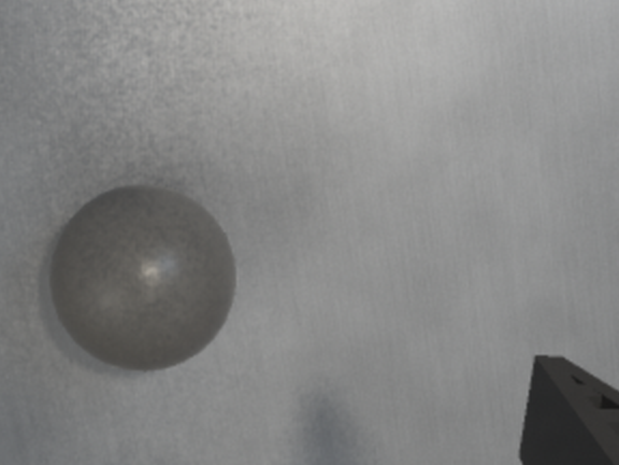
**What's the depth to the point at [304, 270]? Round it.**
11 inches.

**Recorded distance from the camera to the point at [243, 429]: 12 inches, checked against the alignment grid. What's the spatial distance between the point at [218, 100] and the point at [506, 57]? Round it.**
3 inches.

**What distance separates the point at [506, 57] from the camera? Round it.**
11 inches.

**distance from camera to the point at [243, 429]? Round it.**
12 inches.

